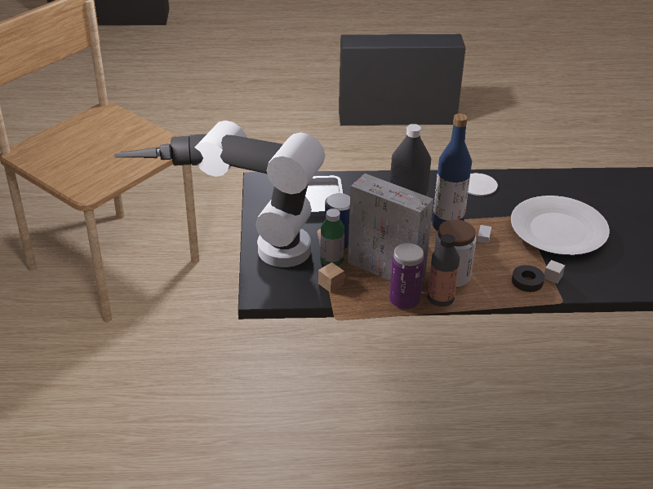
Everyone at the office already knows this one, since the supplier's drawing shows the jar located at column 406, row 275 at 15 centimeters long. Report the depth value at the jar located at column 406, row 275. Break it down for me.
Real span ~ 15.0 cm (given)
Edge pixels: (404, 308), (409, 243)
Span in pixels = sqrt((409 - 404)**2 + (308 - 243)**2) = 65 px
Focal length ~ 950 px
Depth = focal length * real span / span in pixels = 950 * 15.0 / 65 = 219.2 cm
